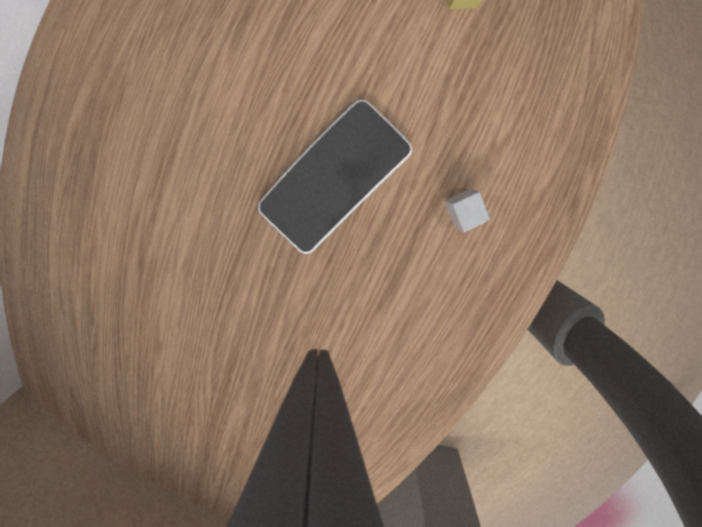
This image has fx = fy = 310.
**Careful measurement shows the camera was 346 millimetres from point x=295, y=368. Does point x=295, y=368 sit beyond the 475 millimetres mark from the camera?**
No

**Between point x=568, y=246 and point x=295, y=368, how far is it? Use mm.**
It comes to 353 millimetres.

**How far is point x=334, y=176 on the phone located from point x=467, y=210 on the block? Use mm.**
I get 124 millimetres.

